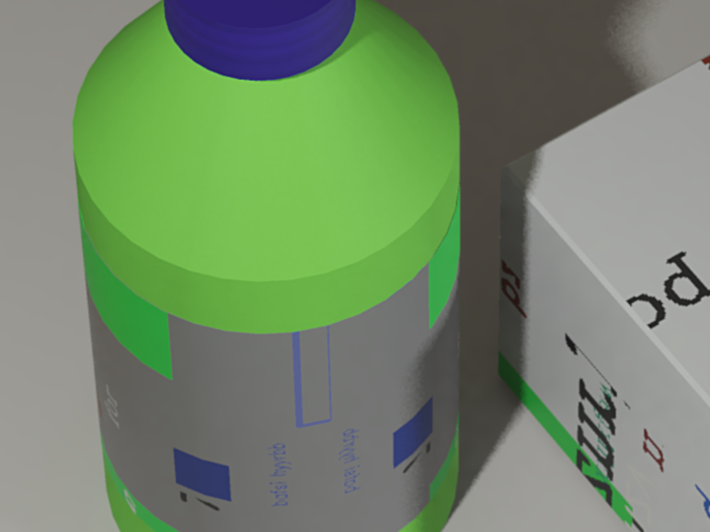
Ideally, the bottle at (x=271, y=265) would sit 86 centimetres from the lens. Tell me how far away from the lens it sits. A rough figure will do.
80 centimetres

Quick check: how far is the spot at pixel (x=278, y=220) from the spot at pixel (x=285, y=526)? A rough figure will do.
8 centimetres

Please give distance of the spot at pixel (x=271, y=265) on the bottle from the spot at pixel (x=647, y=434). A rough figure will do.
9 centimetres

